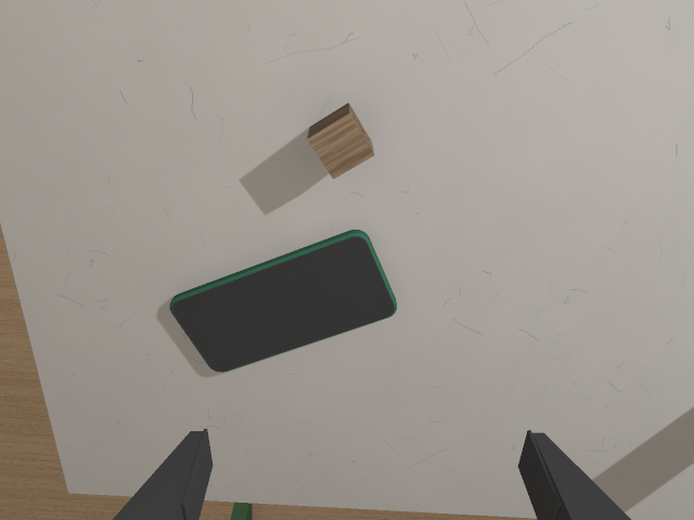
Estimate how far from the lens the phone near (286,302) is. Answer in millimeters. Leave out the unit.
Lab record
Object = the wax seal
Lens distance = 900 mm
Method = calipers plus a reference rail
350
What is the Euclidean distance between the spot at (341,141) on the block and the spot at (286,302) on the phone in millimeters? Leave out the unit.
125
